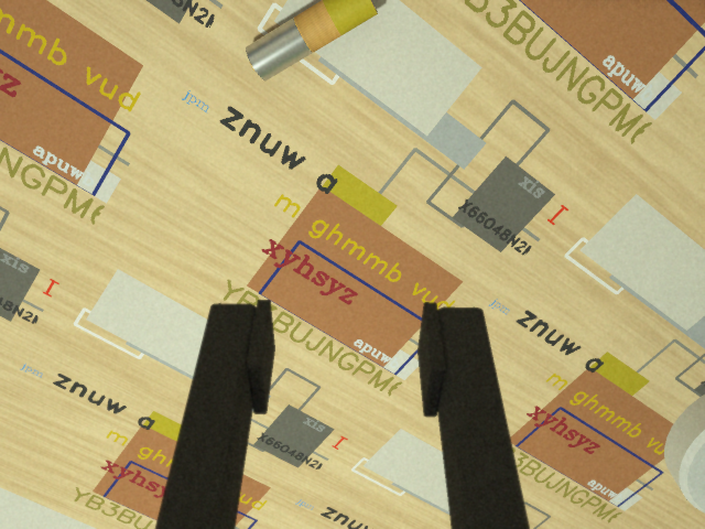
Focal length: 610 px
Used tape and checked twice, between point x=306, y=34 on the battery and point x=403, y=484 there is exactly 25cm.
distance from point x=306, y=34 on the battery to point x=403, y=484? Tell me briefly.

25cm

